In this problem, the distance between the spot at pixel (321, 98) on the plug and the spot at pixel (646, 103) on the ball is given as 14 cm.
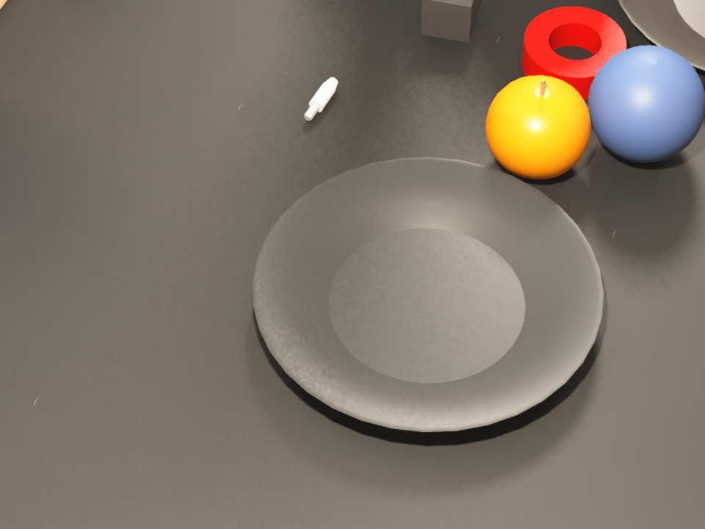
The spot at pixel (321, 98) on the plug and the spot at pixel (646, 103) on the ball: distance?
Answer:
14 cm
